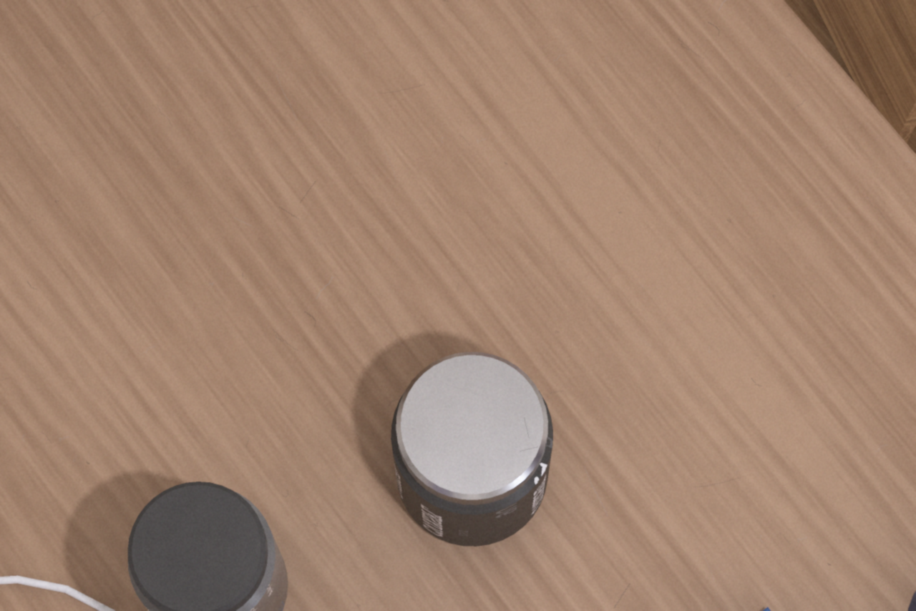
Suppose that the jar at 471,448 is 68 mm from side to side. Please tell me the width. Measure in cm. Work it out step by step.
Actual size: about 6.8 cm (your figure)
Answer: 6.8 cm
